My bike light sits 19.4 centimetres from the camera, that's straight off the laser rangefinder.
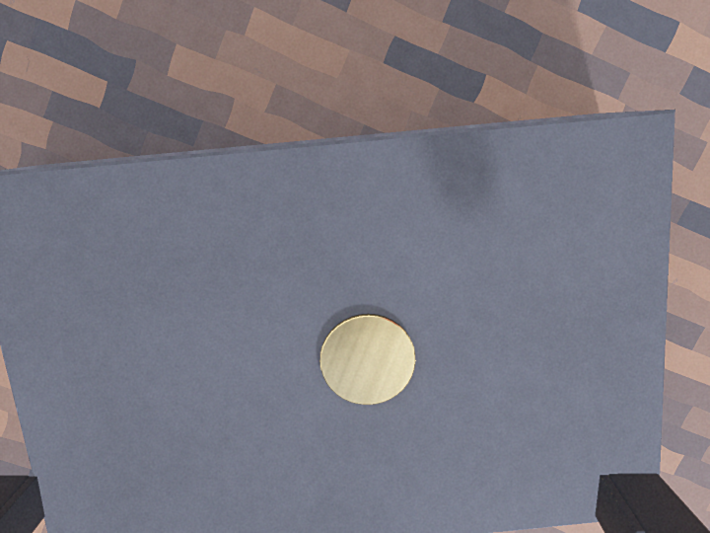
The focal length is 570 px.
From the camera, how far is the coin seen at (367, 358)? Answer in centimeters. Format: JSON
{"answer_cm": 14.6}
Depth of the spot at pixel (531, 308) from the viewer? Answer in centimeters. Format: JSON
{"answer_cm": 14.7}
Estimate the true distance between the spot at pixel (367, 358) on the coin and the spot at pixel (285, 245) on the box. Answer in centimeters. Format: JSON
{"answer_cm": 3.5}
